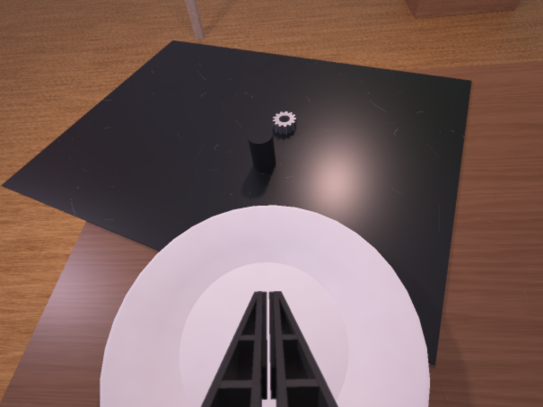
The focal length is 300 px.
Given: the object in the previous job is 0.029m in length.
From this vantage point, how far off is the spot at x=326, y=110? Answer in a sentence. The camera is 0.385m from the spot at x=326, y=110.
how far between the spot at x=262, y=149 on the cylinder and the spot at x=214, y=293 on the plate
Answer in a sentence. I get 0.144m.
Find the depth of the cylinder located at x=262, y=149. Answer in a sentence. It's about 0.303m away.
